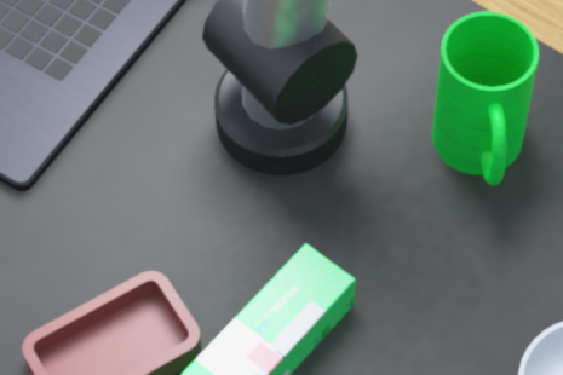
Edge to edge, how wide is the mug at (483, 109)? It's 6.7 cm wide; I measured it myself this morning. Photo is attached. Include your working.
Actual span = 6.7 cm (given)
So the width is 6.7 cm.
